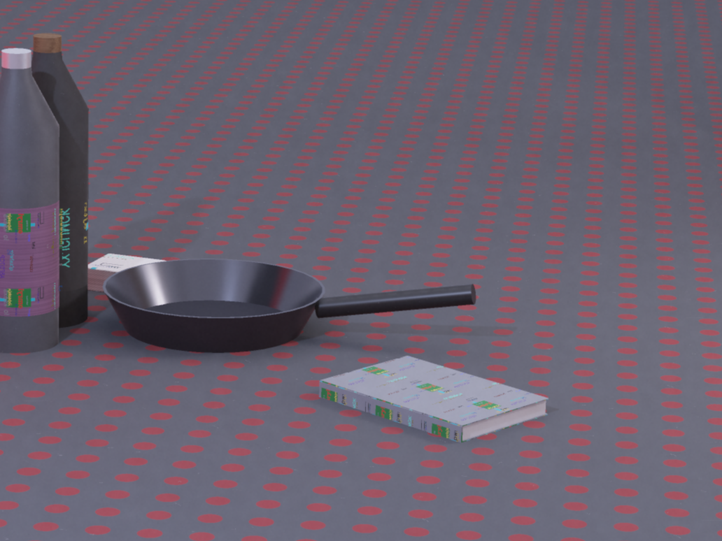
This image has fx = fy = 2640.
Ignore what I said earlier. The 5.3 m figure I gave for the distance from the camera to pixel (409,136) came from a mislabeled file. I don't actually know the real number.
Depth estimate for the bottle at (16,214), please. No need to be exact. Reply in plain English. It's roughly 2.7 m from the lens.
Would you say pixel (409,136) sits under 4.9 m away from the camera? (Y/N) Y
